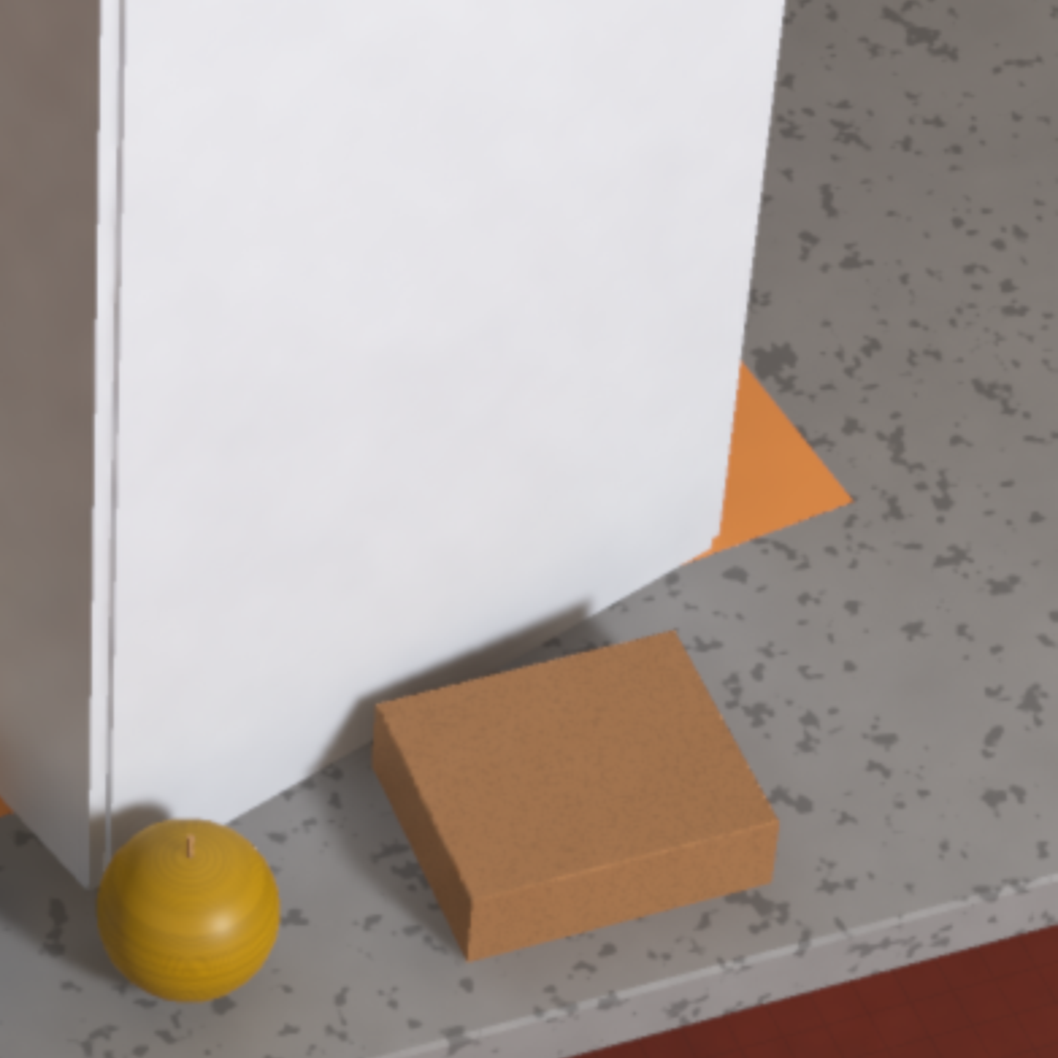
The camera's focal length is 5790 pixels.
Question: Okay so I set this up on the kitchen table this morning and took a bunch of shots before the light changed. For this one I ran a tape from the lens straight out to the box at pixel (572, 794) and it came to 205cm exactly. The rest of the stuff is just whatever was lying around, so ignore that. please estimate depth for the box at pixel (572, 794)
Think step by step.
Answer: Depth = 205.0 cm (given)
No estimate is needed, so the answer is 205.0 cm.
